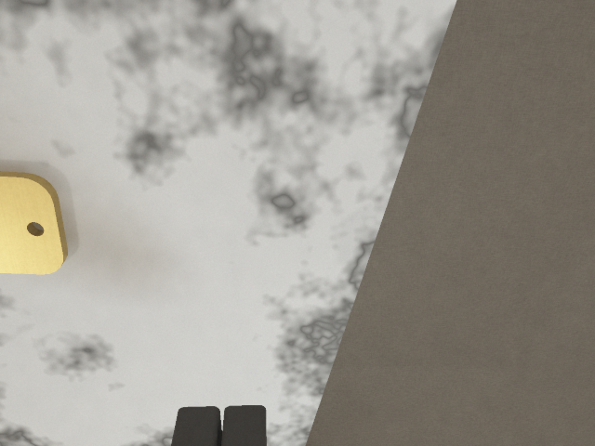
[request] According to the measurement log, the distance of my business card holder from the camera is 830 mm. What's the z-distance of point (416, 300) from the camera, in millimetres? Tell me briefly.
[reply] Looks like 1353 mm.
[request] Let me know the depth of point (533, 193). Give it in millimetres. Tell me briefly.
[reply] 1205 mm.
